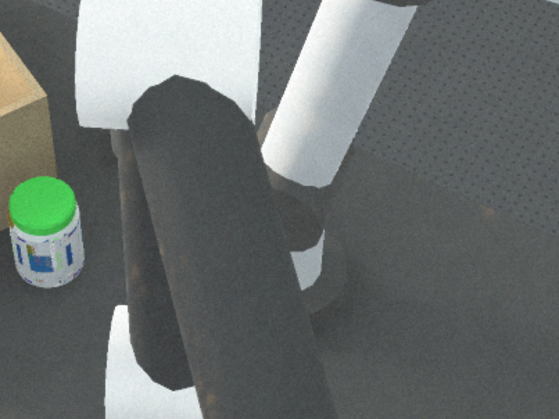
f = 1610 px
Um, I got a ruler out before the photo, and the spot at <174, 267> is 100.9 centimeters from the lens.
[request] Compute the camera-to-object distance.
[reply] 100.9 centimeters from the camera.
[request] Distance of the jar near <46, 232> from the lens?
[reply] Depth: 153.1 centimeters.
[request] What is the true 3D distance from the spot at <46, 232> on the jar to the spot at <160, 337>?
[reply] I get 29.7 centimeters.
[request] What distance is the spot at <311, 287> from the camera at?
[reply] That's 157.5 centimeters.
